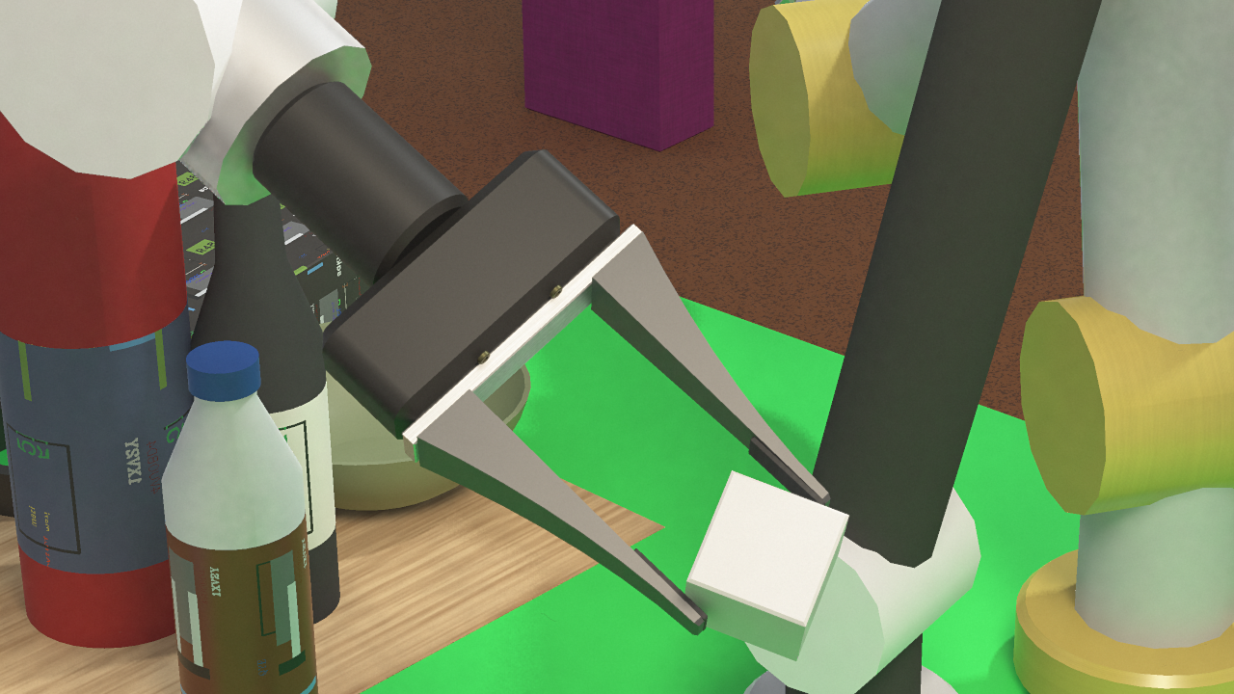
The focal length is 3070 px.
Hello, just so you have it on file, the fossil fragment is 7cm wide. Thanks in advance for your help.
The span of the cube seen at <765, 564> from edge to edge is 4cm.
